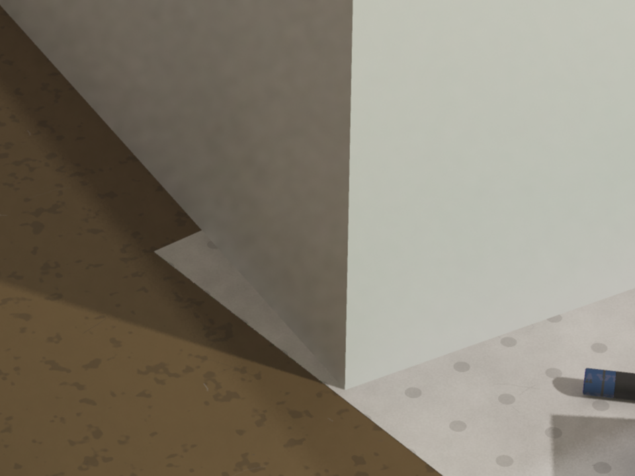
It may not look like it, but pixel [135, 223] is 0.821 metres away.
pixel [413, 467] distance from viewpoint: 0.698 metres
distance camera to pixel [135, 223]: 0.821 metres
